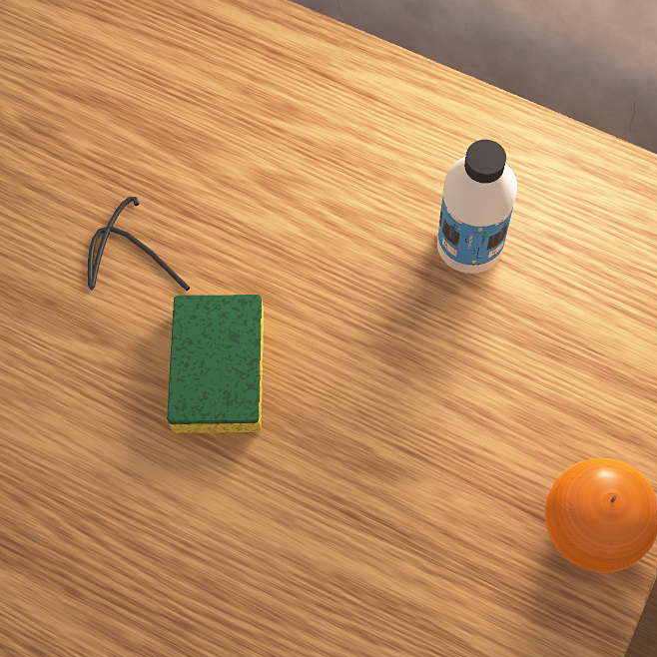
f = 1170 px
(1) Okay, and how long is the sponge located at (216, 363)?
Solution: around 111 mm
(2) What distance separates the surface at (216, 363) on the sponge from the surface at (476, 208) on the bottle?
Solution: around 235 mm
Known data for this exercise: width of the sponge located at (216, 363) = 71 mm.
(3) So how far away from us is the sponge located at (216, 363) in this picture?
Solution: around 905 mm
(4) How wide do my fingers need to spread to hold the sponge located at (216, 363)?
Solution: 71 mm
